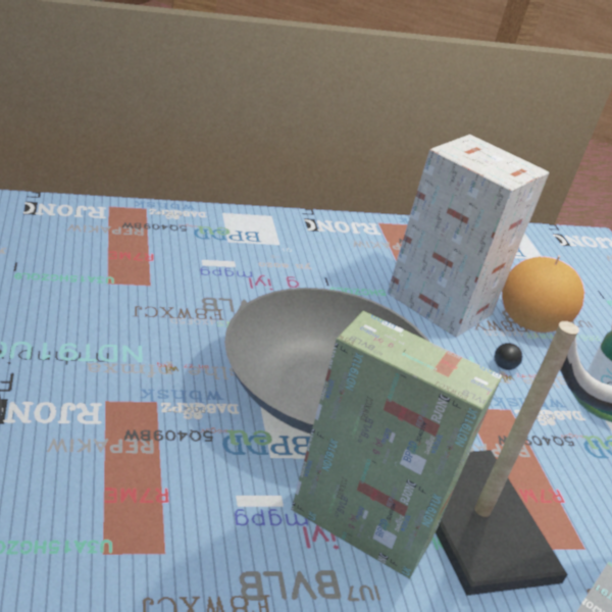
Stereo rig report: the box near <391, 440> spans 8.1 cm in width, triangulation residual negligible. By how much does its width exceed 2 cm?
6.1 cm
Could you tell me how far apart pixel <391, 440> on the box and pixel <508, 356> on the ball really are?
approximately 23.7 cm
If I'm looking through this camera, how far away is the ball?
approximately 63.5 cm
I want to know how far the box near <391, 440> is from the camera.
approximately 43.7 cm
